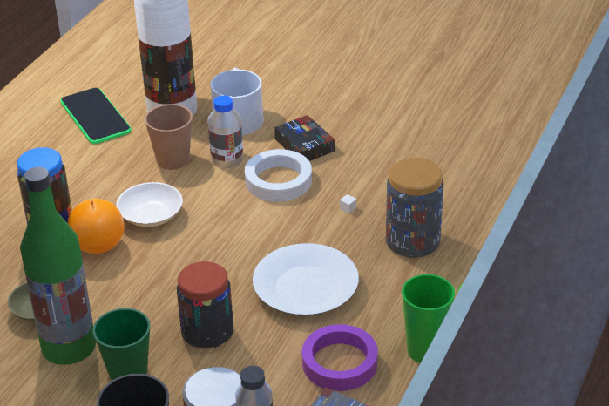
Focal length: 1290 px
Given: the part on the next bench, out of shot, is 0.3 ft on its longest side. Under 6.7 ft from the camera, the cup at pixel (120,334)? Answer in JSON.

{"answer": true}

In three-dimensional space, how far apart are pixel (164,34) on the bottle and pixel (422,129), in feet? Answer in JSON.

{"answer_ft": 1.5}

